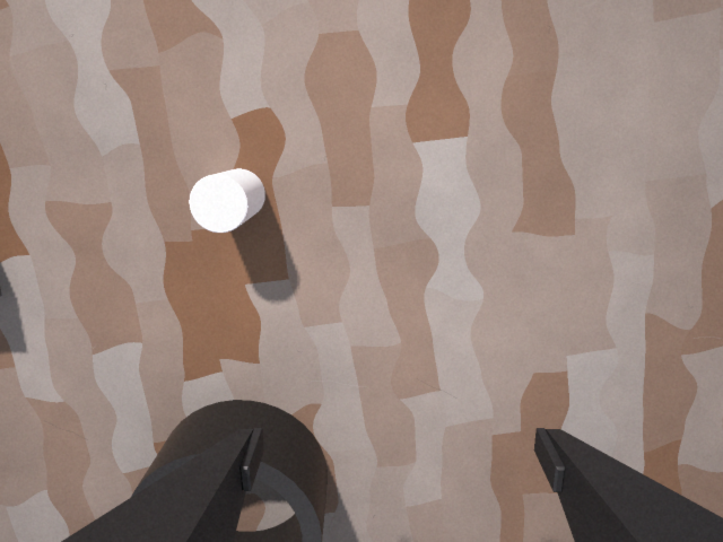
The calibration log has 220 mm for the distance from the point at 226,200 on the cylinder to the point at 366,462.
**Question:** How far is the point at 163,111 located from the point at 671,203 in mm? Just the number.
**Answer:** 327

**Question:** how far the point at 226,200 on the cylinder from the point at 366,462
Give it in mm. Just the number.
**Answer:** 220

